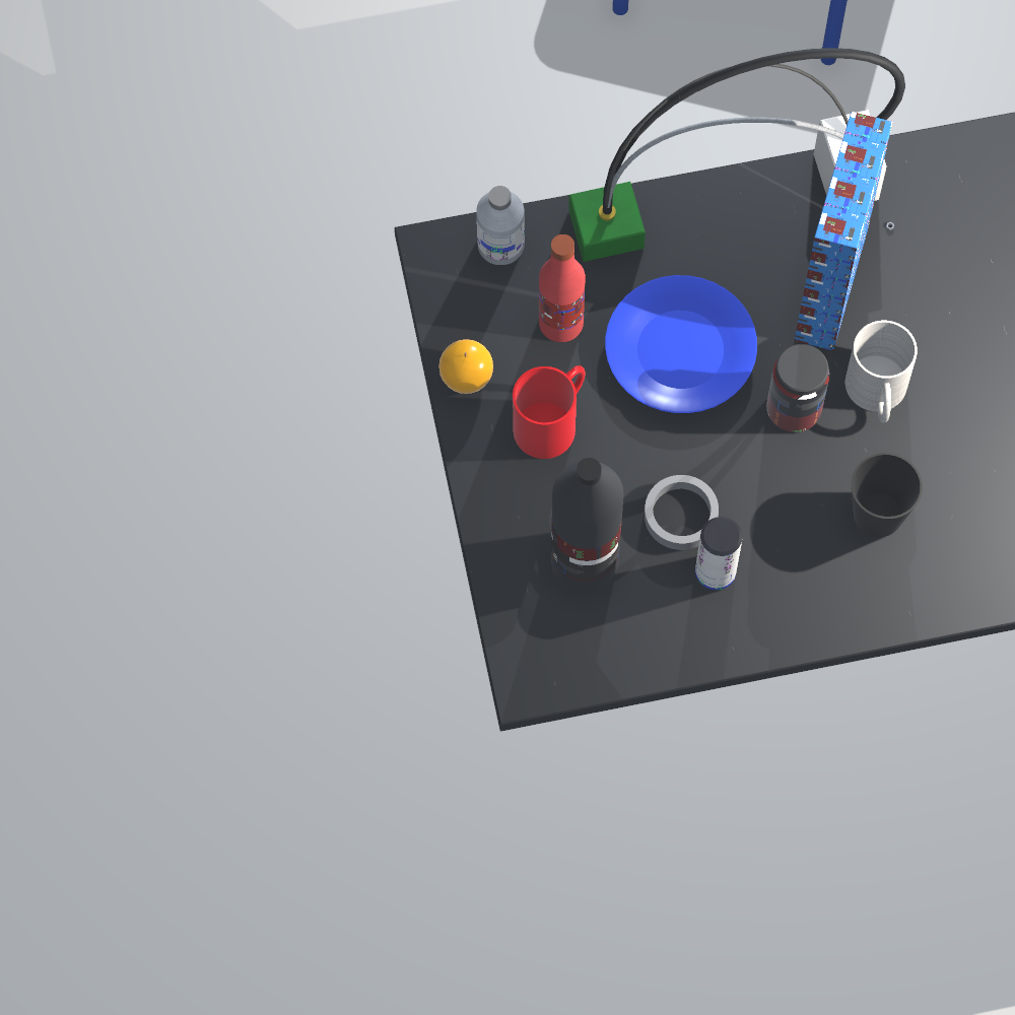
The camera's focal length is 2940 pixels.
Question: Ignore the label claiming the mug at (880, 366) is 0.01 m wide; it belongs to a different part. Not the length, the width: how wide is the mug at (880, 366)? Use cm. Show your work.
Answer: Distance: about 382.7 cm
Edge pixels: (849, 361), (910, 378)
Span in pixels = sqrt((910 - 849)^2 + (378 - 361)^2) = 63 px
True span = distance * span in pixels / focal length = 382.7 * 63 / 2940 = 8.2 cm
